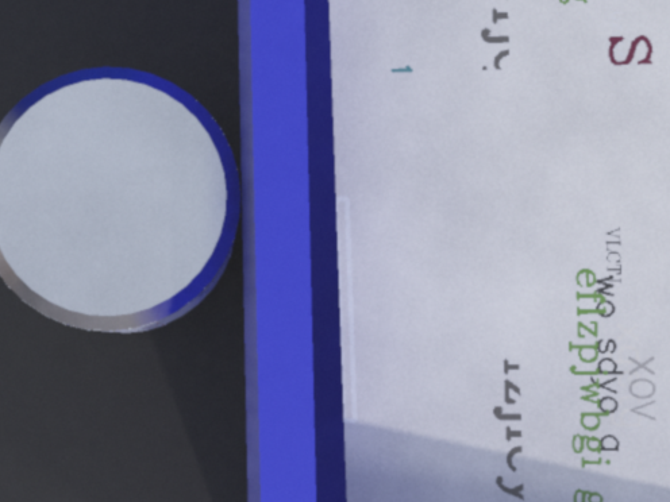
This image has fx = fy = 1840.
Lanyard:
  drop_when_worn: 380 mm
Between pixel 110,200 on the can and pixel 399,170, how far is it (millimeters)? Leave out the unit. 81
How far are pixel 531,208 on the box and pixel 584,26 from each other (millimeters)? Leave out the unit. 49
